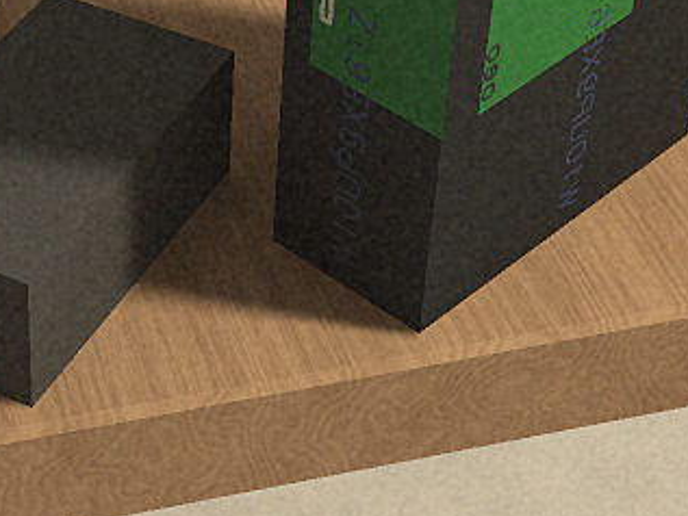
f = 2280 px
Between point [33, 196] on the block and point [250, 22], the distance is 11cm.
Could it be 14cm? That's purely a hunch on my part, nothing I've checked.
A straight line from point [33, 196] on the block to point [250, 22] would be 11cm long.
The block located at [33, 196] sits 42cm from the camera.
